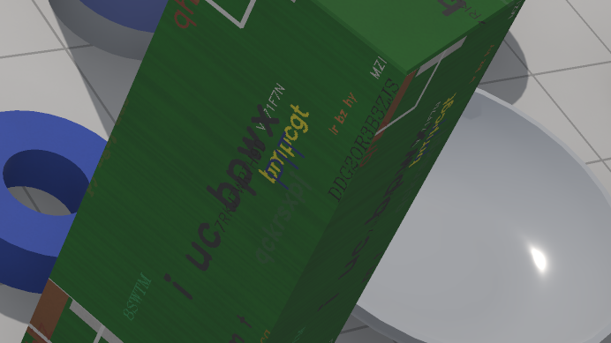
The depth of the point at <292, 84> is 65 centimetres.
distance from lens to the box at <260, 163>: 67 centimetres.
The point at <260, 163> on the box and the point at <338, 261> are 5 centimetres apart.
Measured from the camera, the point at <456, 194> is 92 centimetres away.
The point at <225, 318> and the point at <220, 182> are 5 centimetres apart.
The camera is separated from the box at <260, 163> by 67 centimetres.
